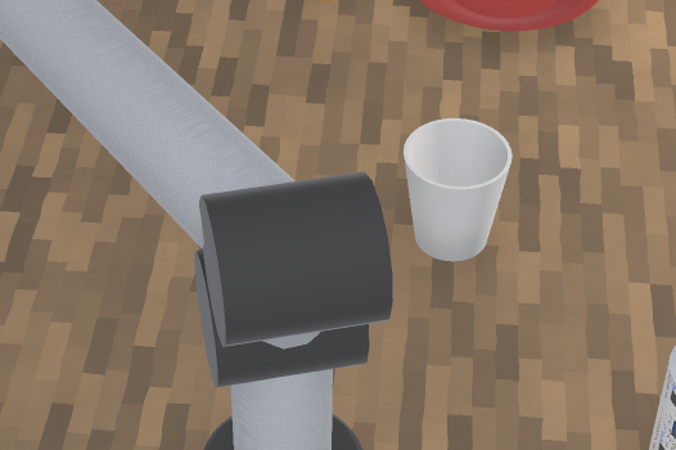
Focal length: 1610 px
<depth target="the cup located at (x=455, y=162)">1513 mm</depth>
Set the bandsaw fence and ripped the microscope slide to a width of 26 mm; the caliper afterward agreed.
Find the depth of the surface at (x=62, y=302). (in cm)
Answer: 145.7 centimetres.
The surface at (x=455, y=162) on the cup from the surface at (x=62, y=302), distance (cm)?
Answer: 38.7 centimetres.
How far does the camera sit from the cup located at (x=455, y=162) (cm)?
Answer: 151.3 centimetres.
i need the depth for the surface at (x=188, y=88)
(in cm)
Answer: 115.4 centimetres.
